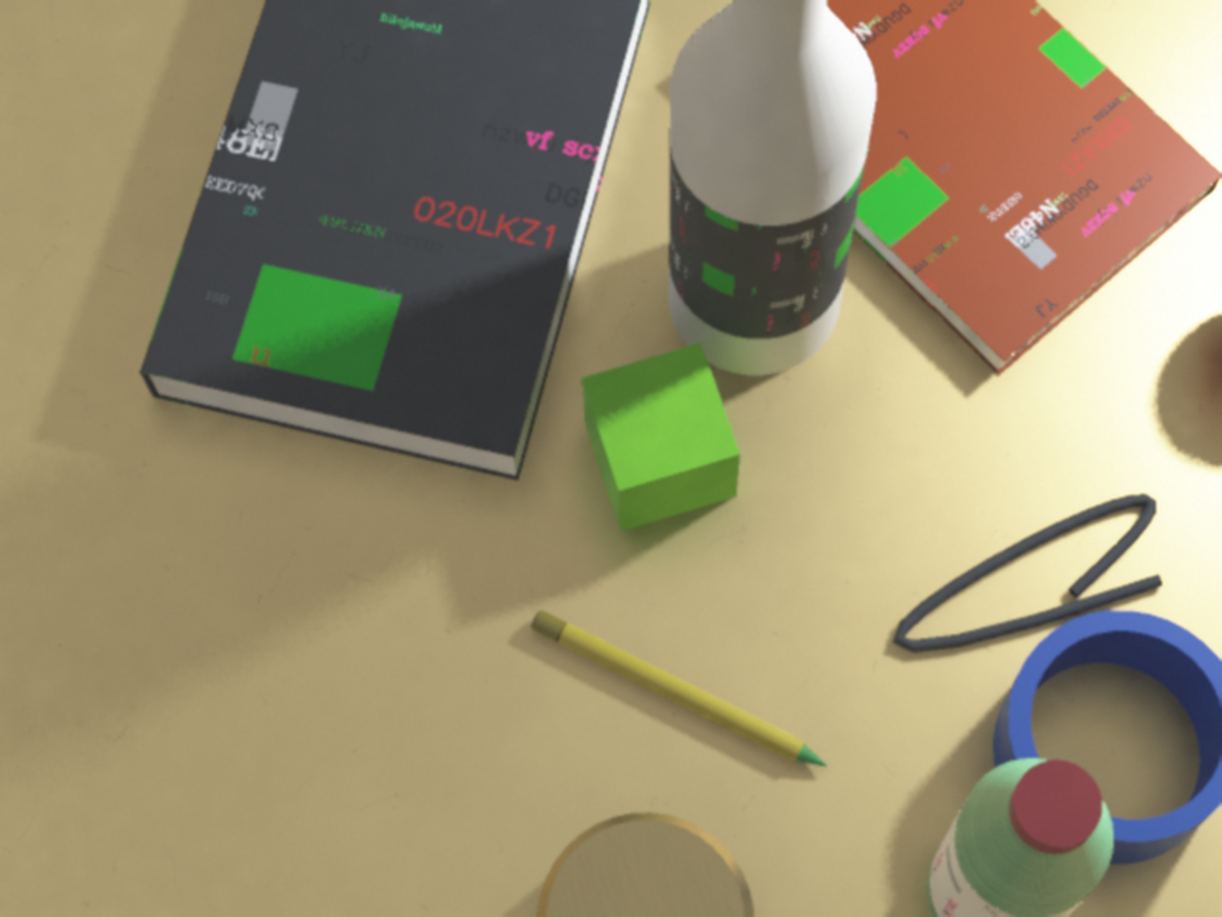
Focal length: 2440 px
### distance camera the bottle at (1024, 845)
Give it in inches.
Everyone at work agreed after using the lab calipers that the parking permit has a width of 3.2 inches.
33.1 inches

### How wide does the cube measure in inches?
2.2 inches

